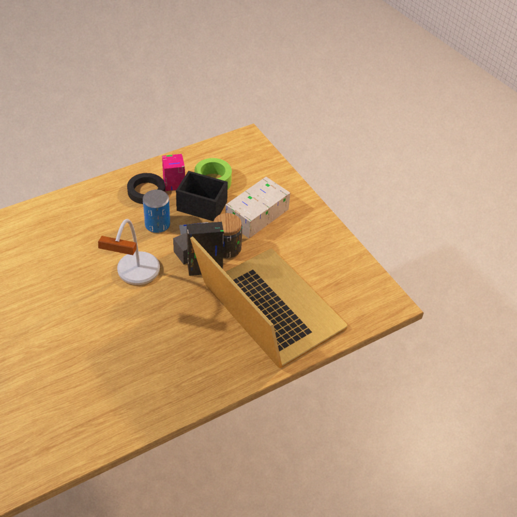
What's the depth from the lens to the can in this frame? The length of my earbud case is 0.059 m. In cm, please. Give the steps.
Physical span ≈ 12.5 cm
Edge pixels: (155, 189), (158, 232)
Span in the image = √((158 − 155)² + (232 − 189)²) = 43 px
Focal length ≈ 820 px
Depth = focal length × physical span / span in the image = 820 × 12.5 / 43 = 238.4 cm
